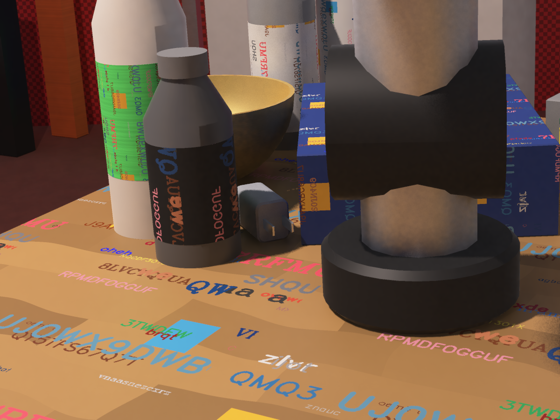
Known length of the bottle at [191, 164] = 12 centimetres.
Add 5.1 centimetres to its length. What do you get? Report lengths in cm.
17.1 centimetres
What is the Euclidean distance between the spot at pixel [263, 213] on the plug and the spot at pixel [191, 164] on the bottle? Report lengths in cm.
Approx. 6.3 centimetres
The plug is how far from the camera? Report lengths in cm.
Approx. 64.9 centimetres
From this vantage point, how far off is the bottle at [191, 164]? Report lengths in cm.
Approx. 60.5 centimetres
